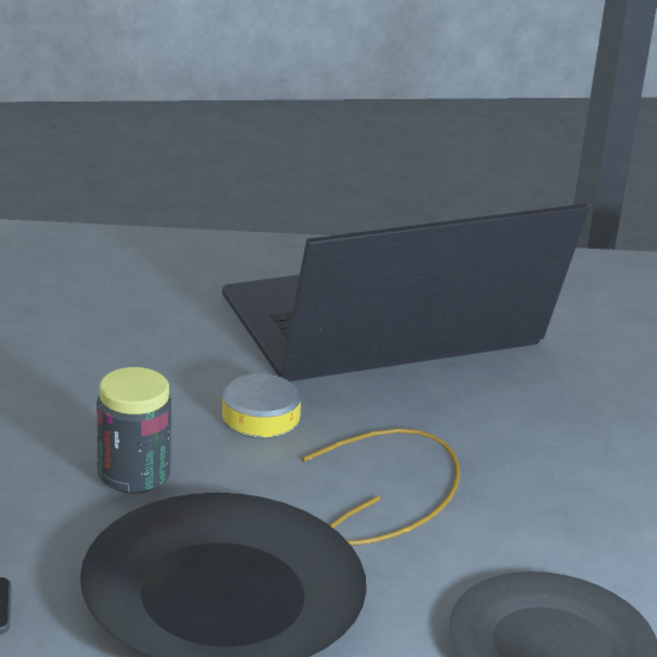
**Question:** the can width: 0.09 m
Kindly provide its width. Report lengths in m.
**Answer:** 0.09 m

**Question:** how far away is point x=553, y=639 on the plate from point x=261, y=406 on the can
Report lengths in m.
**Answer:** 0.46 m

